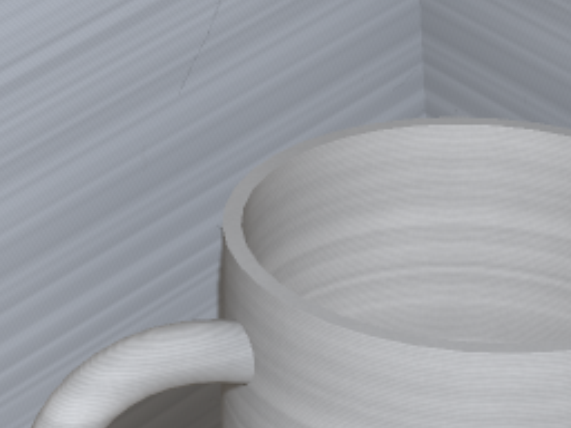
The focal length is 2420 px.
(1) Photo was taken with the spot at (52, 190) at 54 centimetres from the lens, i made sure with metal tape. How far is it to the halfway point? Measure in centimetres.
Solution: 27 centimetres
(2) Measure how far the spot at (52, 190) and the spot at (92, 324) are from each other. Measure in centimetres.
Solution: 4.3 centimetres
